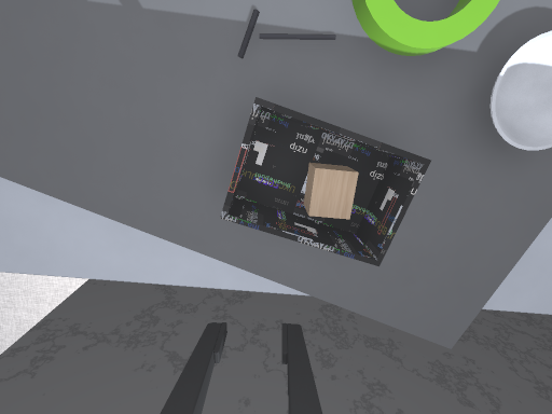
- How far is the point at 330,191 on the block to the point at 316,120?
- They're about 6.3 cm apart.
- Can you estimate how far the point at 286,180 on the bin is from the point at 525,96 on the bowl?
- It comes to 22.5 cm.
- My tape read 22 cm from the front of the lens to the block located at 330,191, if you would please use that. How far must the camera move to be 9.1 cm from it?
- It works out to 12.9 cm.
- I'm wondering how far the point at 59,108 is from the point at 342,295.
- It comes to 31.6 cm.
